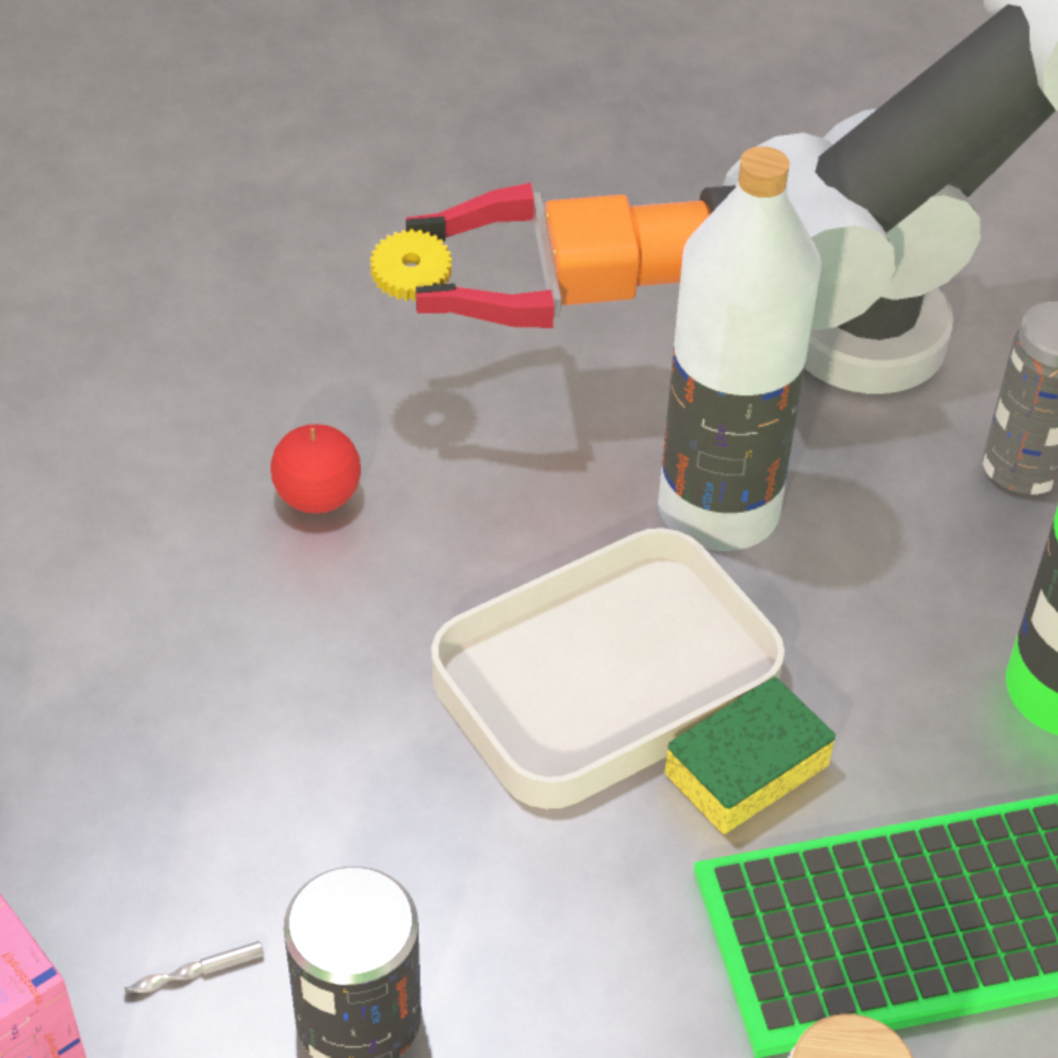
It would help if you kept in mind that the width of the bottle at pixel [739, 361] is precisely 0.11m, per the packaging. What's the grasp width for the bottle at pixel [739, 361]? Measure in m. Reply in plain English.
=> It's 0.11m.
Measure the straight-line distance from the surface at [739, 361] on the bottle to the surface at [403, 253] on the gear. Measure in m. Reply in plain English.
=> Straight line: 0.33m.
